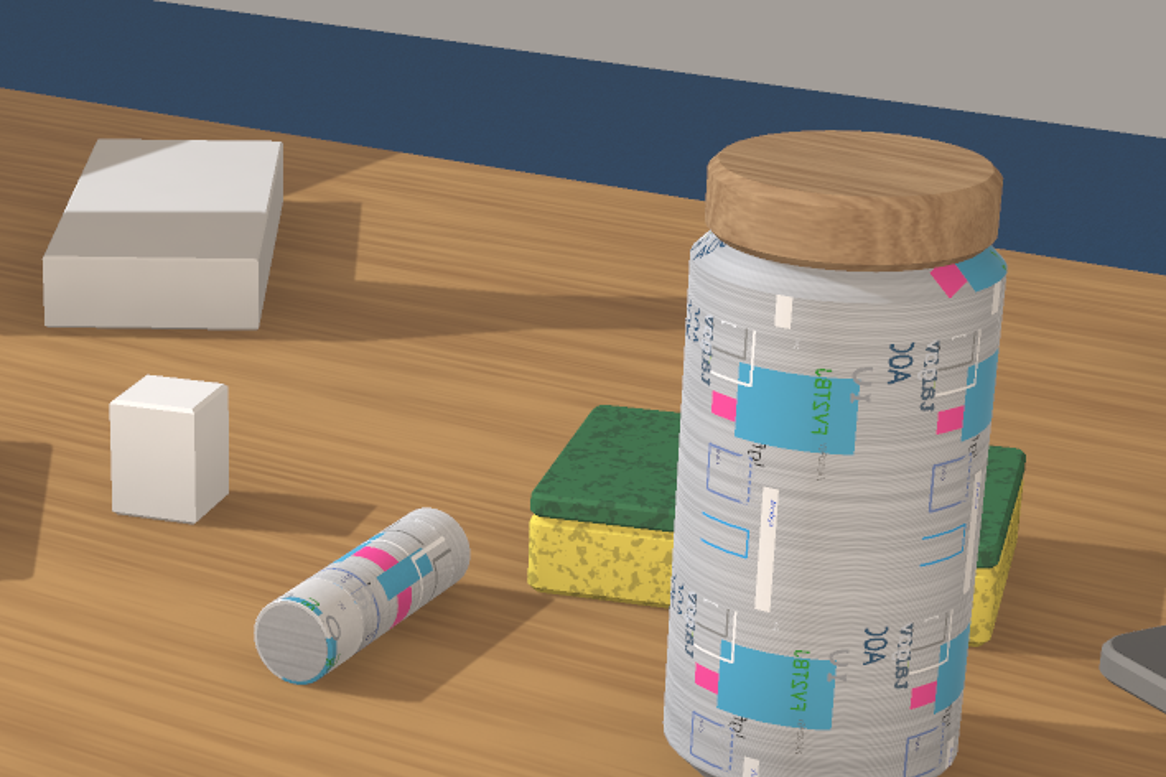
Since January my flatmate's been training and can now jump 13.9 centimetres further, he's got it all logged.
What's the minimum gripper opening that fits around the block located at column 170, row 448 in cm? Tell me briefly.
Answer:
Something like 3.2 cm.
